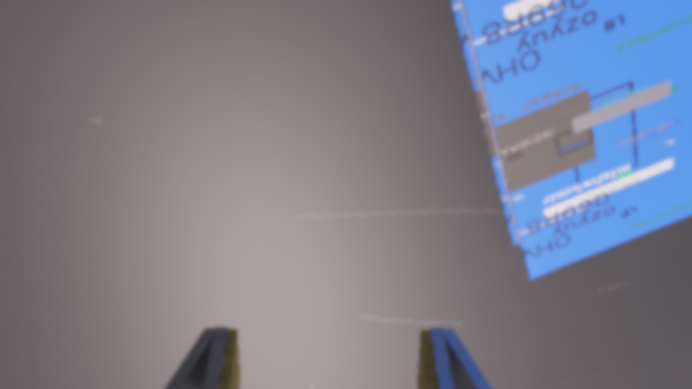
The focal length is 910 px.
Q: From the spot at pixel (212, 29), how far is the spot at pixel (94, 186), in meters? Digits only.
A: 0.046
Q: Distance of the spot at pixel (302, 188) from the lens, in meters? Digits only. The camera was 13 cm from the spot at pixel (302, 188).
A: 0.13
